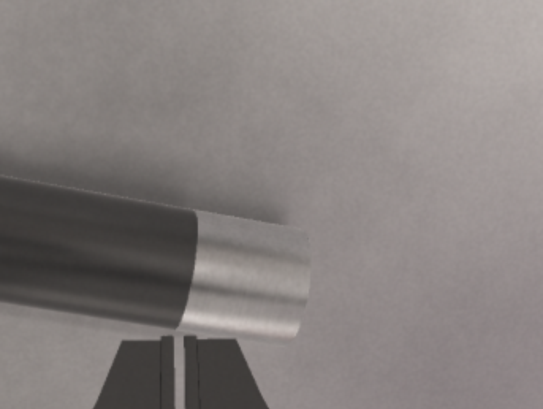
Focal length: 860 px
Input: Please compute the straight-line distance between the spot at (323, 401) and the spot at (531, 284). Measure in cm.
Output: 4.1 cm
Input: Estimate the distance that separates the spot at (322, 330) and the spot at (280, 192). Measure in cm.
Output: 2.6 cm
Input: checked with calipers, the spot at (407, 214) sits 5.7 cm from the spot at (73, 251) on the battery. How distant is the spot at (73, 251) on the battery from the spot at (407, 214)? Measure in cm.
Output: 5.7 cm
